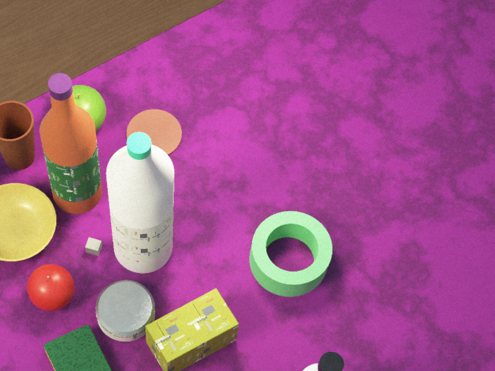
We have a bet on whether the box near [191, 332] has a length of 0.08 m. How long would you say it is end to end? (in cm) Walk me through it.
Distance from the camera ≈ 150.3 cm
Endpoints: (153, 353), (230, 311)
Size in the image = √((230 - 153)² + (353 - 311)²) = 88 px
Focal length ≈ 1080 px
Real size = distance from the camera · size in the image / focal length = 150.3 · 88 / 1080 = 12.2 cm
